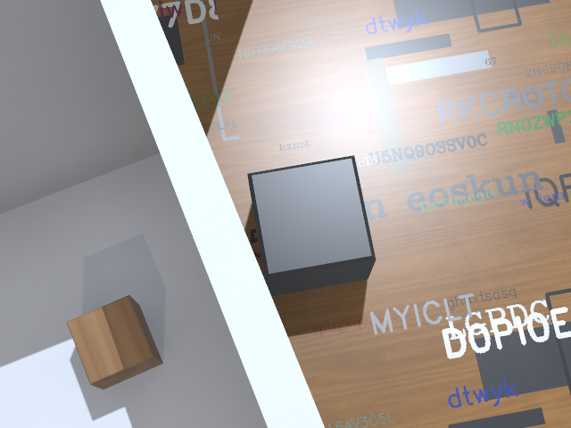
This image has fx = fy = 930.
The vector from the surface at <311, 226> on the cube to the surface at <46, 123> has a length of 10 cm.
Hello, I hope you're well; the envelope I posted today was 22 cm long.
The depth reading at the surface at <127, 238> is 39 cm.
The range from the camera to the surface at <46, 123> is 33 cm.
